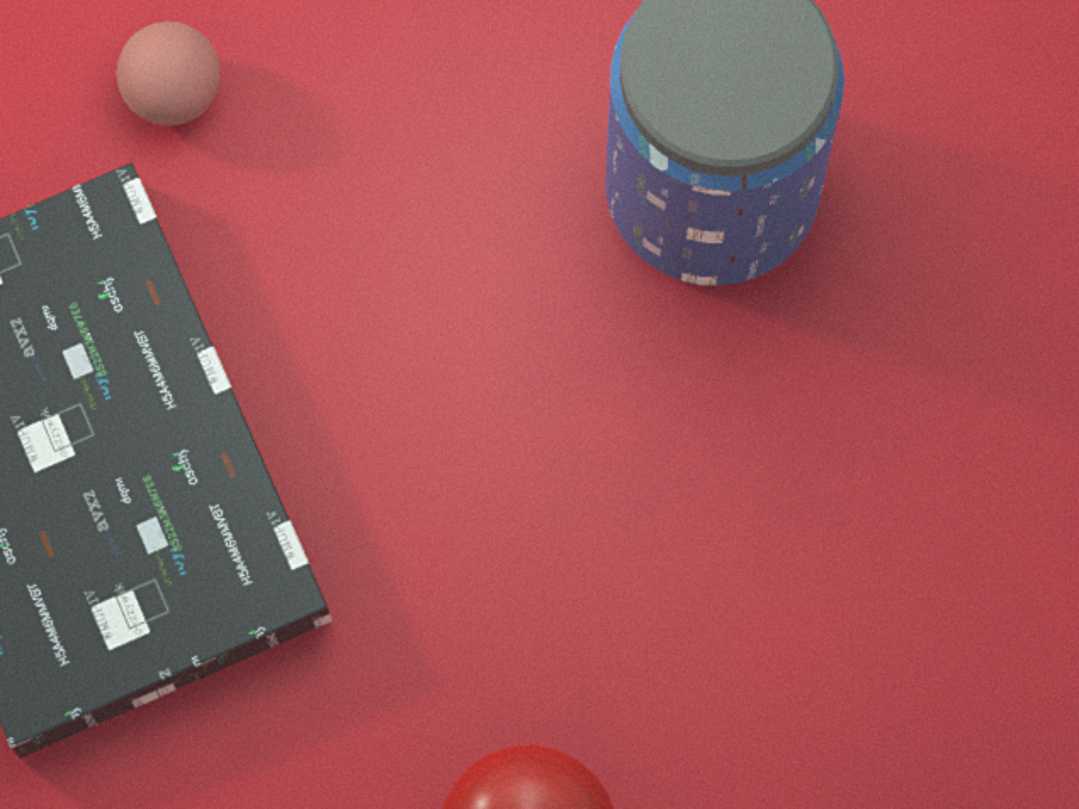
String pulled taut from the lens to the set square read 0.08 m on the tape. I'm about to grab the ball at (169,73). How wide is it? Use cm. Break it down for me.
Distance from the camera ≈ 151.4 cm
Edges: (118, 73), (220, 73)
Size in the image = 220 - 118 = 102 px
Focal length ≈ 3700 px
Actual size = distance from the camera × size in the image / focal length = 151.4 × 102 / 3700 = 4.2 cm
